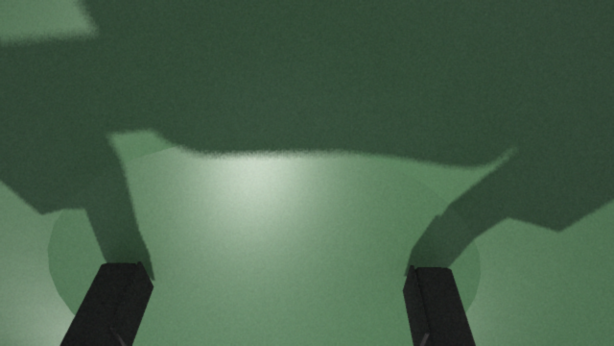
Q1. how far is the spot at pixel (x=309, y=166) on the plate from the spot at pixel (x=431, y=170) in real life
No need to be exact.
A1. Approx. 3 centimeters

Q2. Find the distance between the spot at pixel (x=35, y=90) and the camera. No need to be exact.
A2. Approx. 6 centimeters

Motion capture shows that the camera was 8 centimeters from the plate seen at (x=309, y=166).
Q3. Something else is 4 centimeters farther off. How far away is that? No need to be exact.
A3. 12 centimeters

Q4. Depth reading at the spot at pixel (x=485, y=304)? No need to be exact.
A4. Approx. 11 centimeters

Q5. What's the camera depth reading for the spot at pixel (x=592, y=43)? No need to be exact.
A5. Approx. 5 centimeters

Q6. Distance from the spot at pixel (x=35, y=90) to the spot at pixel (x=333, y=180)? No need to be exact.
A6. Approx. 6 centimeters

